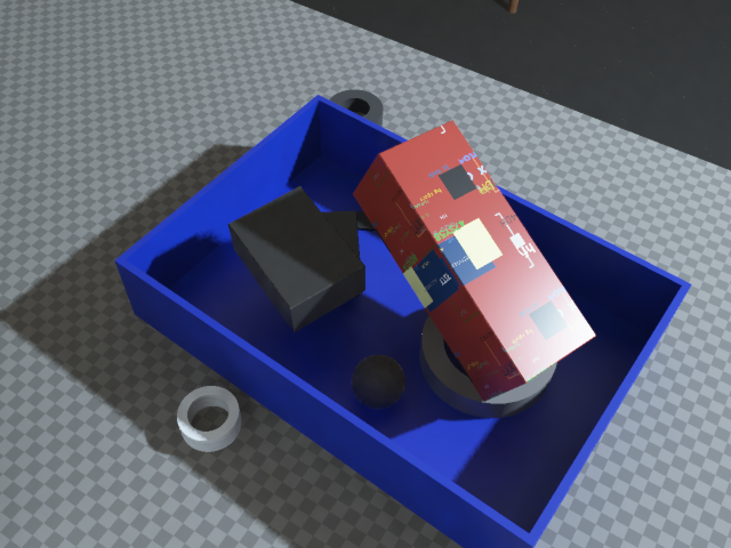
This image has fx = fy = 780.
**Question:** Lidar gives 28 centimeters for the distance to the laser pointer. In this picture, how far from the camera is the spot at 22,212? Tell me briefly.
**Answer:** Close to 75.3 centimeters.

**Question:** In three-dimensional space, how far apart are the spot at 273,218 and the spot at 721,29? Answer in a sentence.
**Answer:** It's about 232.7 centimeters.

